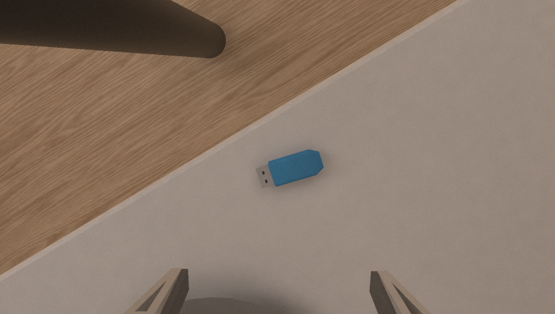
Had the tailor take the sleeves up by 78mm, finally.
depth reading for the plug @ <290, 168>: 245mm
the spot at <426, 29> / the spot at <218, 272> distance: 214mm
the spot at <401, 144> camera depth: 246mm
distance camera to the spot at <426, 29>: 229mm
